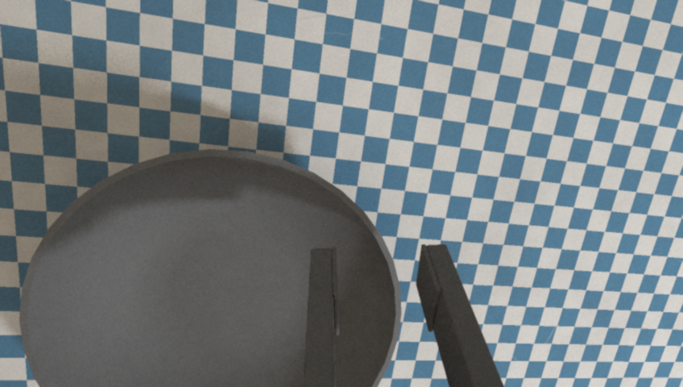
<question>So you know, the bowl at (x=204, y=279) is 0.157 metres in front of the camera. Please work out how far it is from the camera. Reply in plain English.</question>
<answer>The camera is 0.157 metres from the bowl at (x=204, y=279).</answer>
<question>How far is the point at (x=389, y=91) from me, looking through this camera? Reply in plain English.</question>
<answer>0.153 metres from the camera.</answer>
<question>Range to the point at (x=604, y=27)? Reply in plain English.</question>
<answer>Depth: 0.161 metres.</answer>
